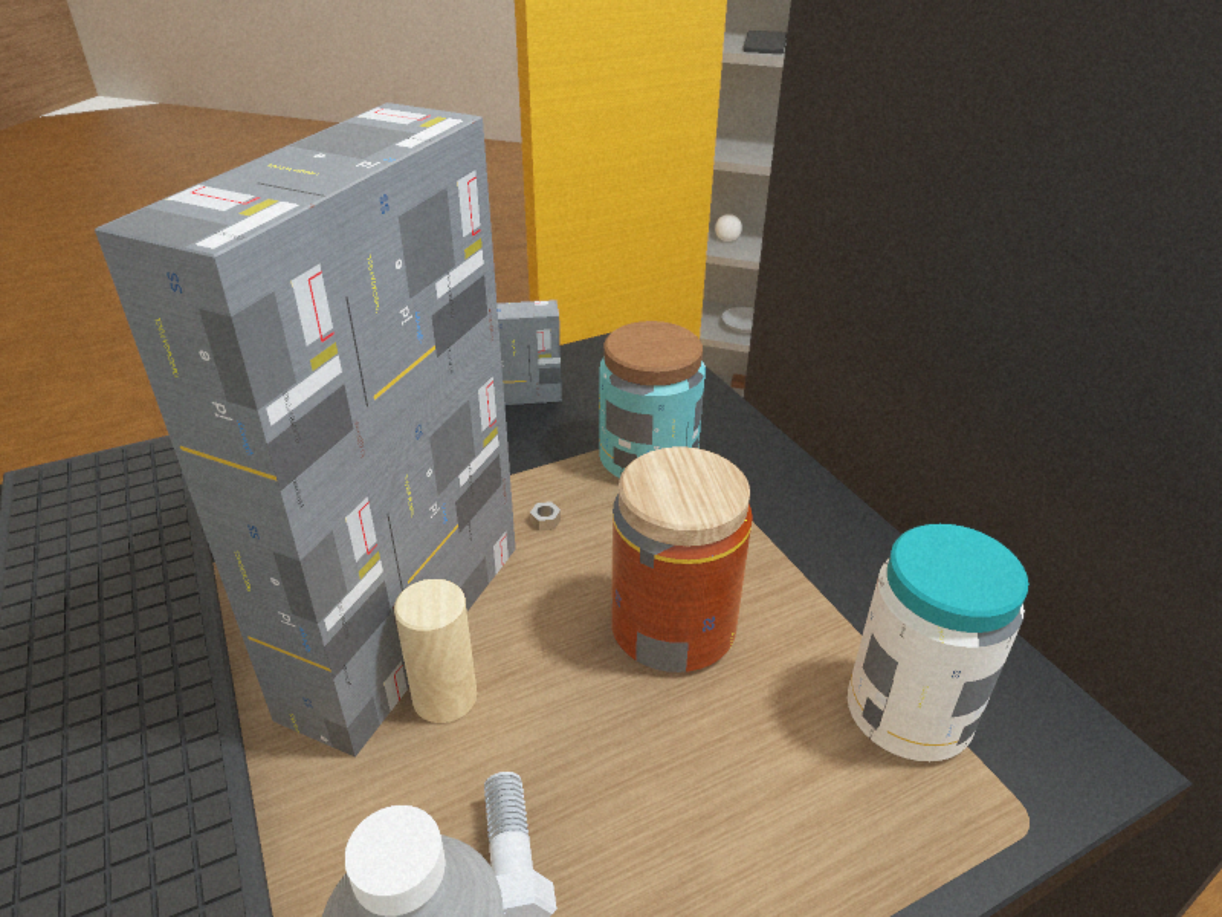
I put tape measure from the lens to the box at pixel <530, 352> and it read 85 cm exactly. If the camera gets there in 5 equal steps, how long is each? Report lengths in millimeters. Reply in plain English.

It works out to 170 mm.

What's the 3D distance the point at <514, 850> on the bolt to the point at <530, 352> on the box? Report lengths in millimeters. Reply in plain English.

Straight line: 487 mm.

